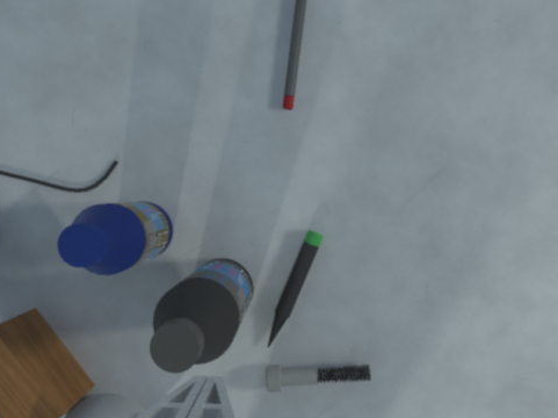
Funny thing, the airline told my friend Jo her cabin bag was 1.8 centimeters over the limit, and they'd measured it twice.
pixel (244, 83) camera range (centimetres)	43.1
